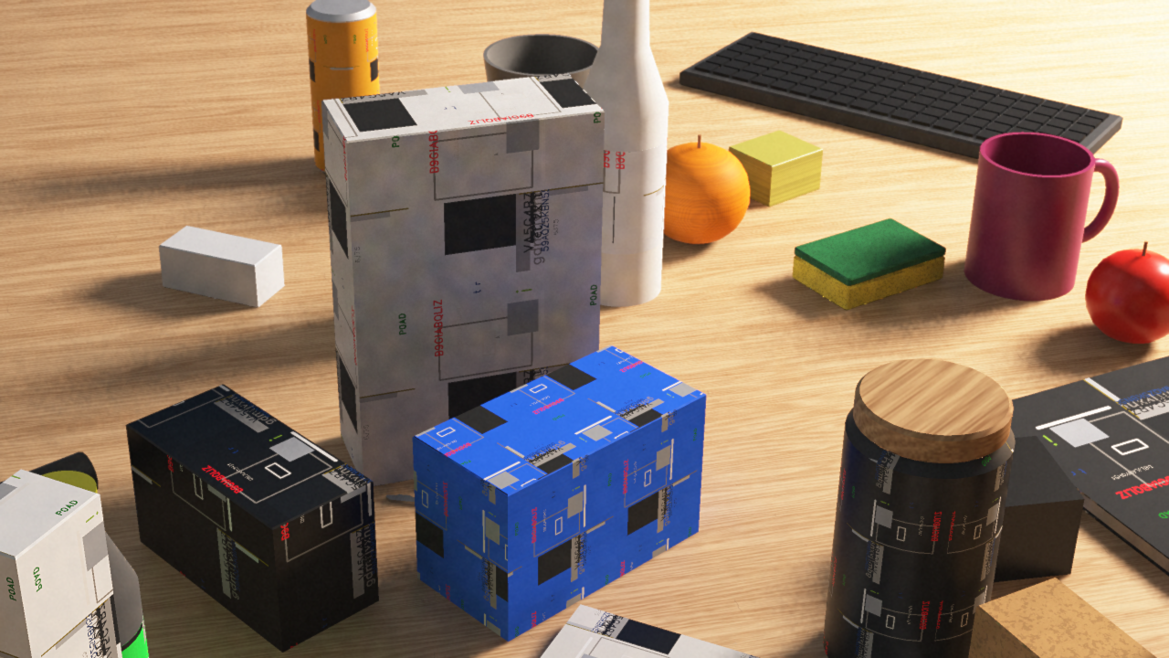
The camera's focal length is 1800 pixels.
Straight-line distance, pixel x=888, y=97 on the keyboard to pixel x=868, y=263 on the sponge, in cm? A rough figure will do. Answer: ~34 cm
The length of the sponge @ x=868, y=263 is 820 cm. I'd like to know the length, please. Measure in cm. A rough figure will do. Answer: I think there's been a mix-up: it looks like 10 cm, not 820 cm.
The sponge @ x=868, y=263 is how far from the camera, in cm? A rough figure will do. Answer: It's roughly 124 cm from the lens.
